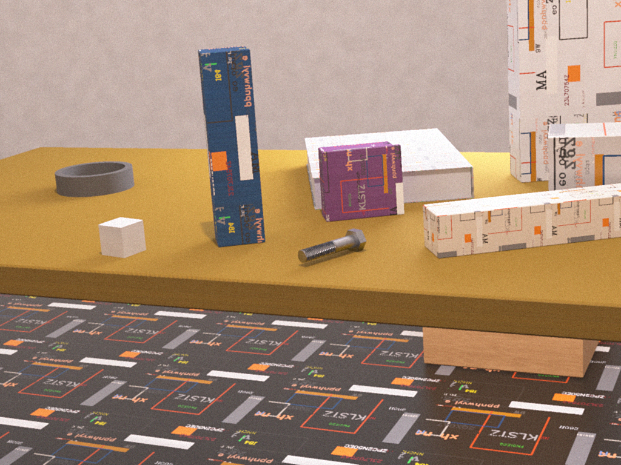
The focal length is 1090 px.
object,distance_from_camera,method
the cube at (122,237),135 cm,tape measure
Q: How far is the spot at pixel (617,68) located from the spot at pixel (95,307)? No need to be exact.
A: 288 cm
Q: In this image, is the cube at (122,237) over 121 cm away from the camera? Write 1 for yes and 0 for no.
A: 1
